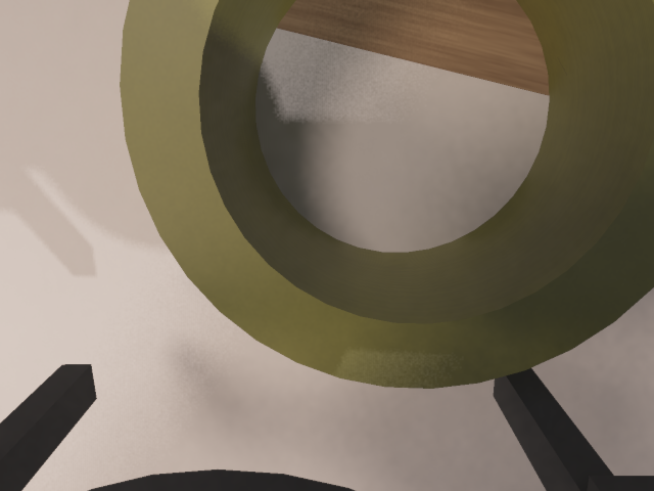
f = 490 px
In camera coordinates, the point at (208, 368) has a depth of 6 inches.
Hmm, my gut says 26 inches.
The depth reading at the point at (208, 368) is 6 inches.
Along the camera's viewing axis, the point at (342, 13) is 4.8 inches out.
